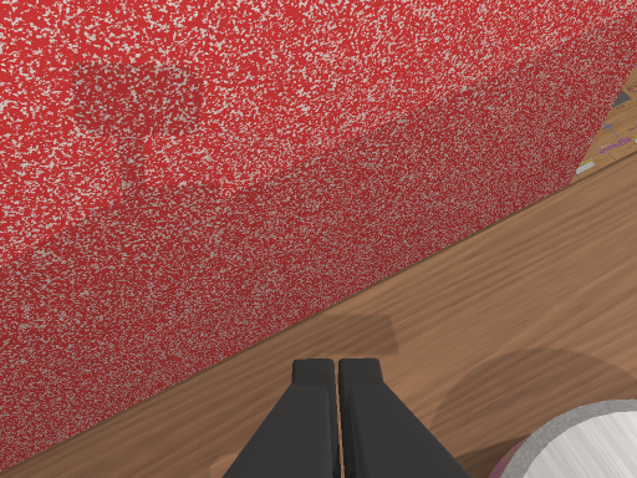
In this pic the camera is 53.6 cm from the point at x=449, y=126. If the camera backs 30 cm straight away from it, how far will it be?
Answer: 83.6 cm
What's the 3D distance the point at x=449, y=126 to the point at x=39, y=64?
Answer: 35.7 cm
